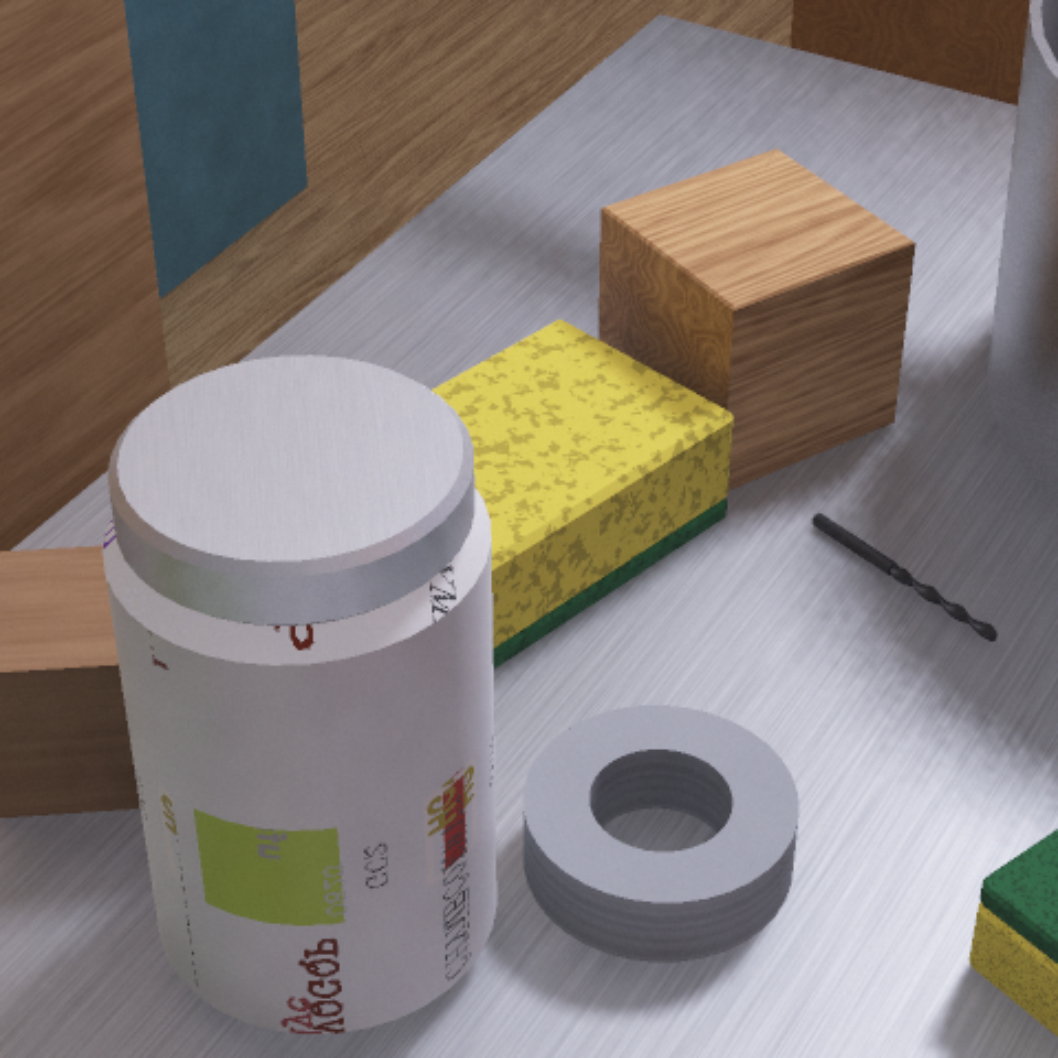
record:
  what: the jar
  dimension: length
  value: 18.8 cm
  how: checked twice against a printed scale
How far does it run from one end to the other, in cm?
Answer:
18.8 cm
